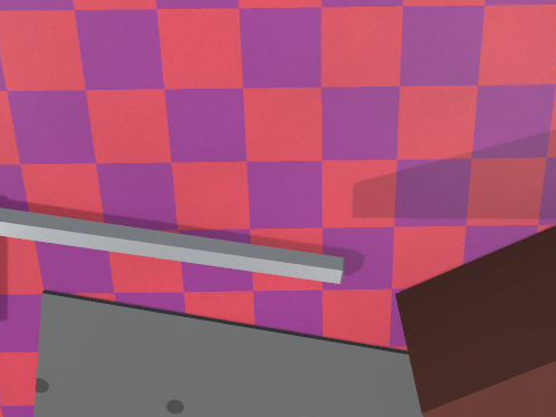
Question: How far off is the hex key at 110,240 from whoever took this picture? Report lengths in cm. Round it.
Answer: 15 centimetres

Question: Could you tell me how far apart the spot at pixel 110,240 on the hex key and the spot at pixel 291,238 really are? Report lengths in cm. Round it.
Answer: 4 centimetres

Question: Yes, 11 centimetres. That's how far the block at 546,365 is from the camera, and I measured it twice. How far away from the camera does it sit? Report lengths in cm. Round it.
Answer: 11 centimetres

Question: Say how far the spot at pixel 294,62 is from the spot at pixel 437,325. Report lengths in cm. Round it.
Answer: 6 centimetres

